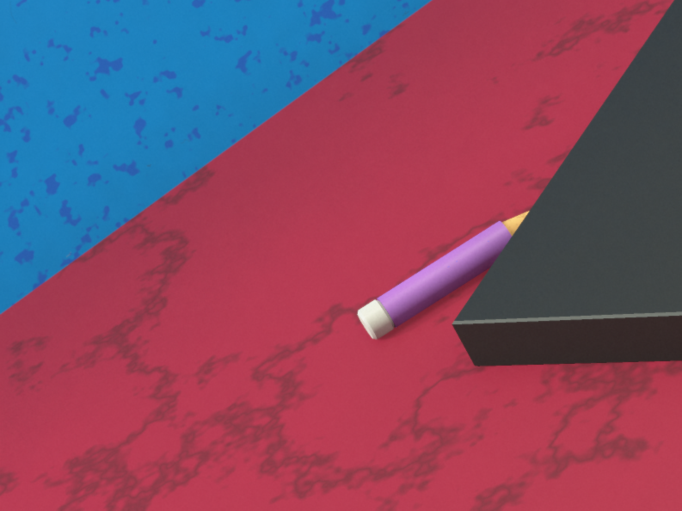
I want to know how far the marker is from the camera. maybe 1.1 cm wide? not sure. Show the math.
Physical size: about 1.2 cm
Opposite edges: (440, 259), (458, 287)
Size in pixels = sqrt((458 - 440)^2 + (287 - 259)^2) = 33 px
Focal length: about 2690 px
Distance = focal length * physical size / size in pixels = 2690 * 1.2 / 33 = 97.8 cm
